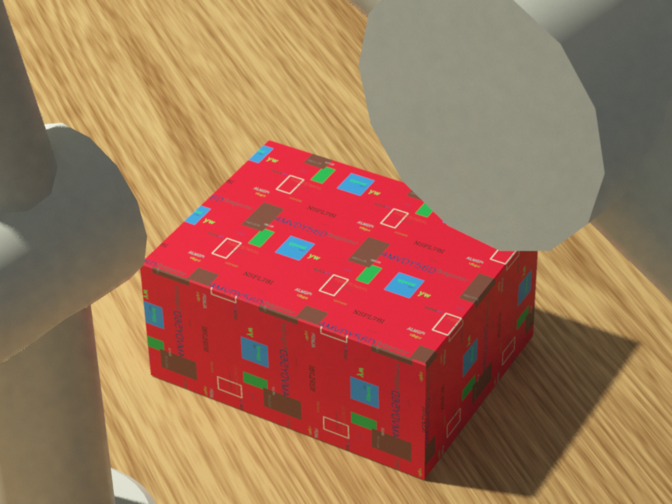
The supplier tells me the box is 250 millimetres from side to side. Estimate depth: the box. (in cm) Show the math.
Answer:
True size = 25.0 cm (as stated)
Opposite edges: (167, 236), (508, 367)
Size in pixels = sqrt((508 - 167)**2 + (367 - 236)**2) = 365 px
Focal length ~ 1950 px
Distance from the camera = focal length * true size / size in pixels = 1950 * 25.0 / 365 = 133.6 cm
